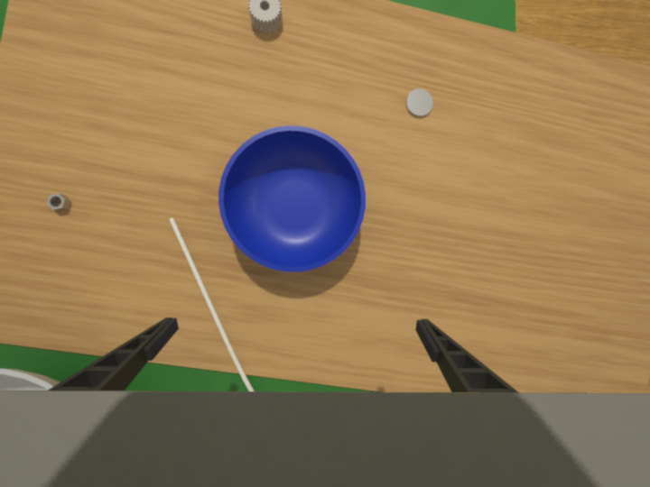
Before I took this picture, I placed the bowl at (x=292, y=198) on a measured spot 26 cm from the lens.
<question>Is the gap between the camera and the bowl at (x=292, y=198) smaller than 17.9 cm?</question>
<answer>No.</answer>
